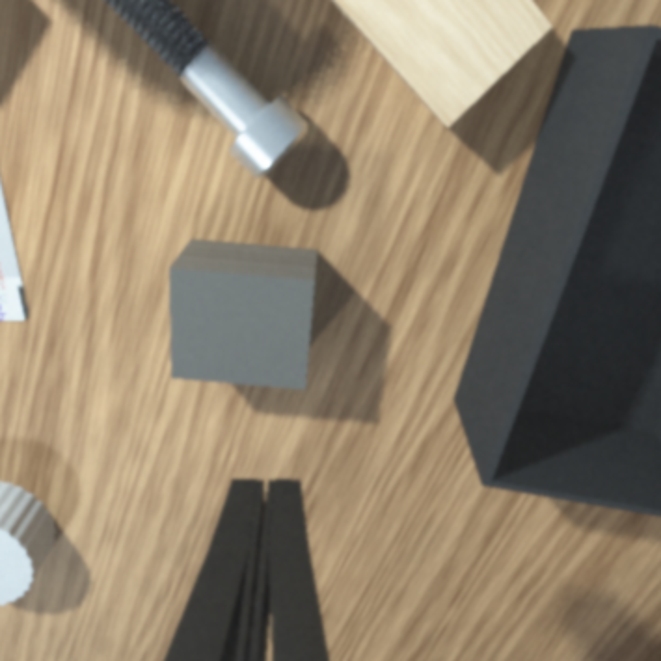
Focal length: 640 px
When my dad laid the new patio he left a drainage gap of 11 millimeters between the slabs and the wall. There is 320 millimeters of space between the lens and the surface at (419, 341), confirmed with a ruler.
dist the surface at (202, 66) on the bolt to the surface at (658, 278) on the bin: 221 millimeters
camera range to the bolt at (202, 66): 247 millimeters
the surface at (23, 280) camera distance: 309 millimeters
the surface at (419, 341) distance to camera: 320 millimeters
